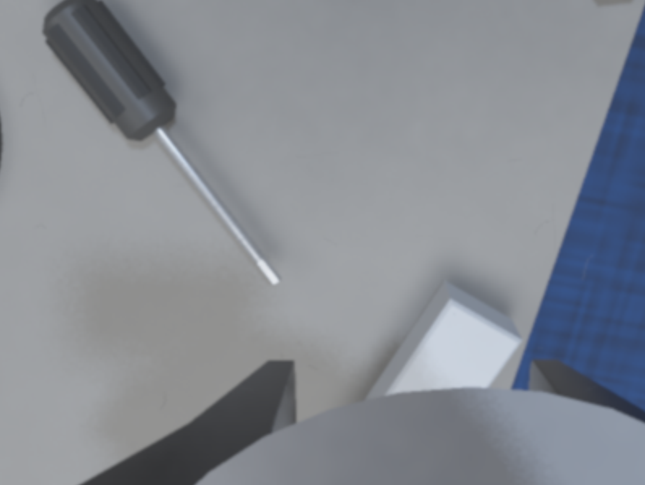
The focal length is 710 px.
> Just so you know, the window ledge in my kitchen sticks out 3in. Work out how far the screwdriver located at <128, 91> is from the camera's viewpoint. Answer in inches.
Around 9in.
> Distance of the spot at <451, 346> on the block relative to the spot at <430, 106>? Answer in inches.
Just about 3in.
